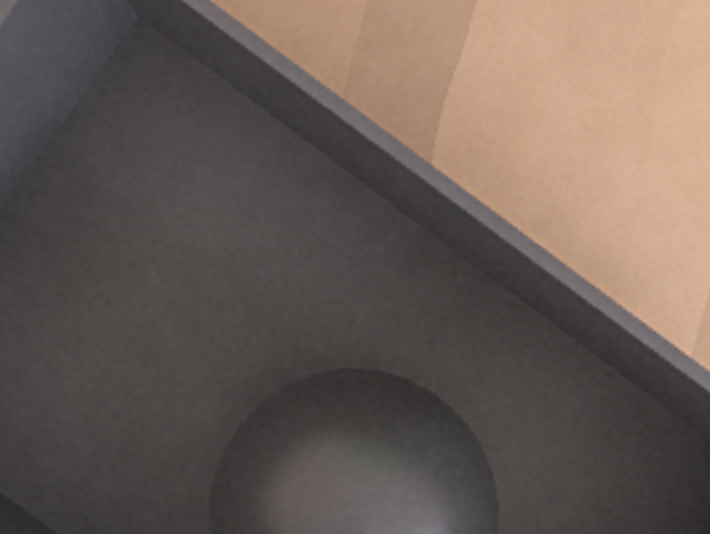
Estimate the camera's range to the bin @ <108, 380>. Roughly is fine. That's 11 inches.
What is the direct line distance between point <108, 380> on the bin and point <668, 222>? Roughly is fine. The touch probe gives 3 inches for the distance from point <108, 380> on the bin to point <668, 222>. 3 inches
